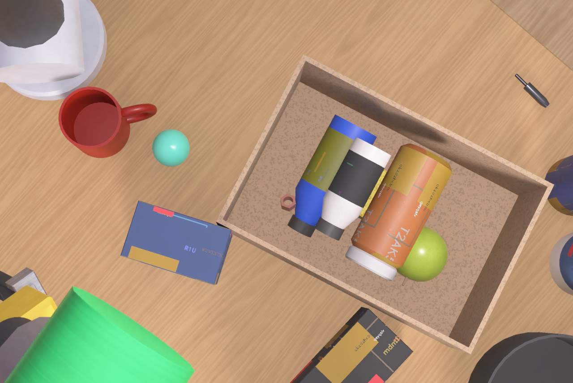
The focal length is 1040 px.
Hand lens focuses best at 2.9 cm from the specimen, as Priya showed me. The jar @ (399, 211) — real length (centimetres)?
14 cm
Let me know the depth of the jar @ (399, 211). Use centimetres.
109 cm
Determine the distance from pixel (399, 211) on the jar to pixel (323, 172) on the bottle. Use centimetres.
9.7 cm
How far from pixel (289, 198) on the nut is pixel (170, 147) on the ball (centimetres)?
14.6 cm
